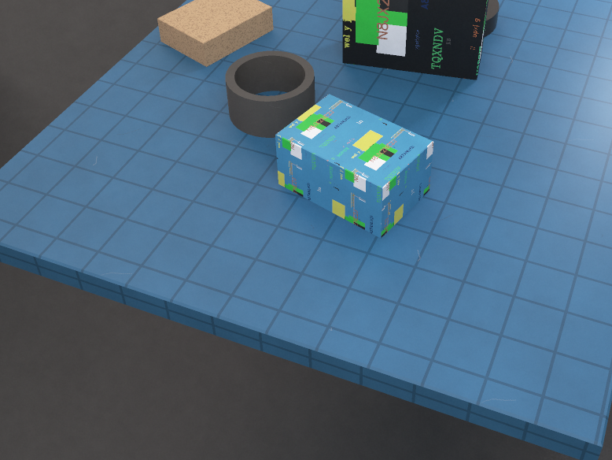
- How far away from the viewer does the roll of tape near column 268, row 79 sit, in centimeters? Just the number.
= 95.6
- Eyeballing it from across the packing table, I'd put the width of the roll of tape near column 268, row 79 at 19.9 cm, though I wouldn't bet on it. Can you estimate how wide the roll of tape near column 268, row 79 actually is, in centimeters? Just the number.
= 9.1
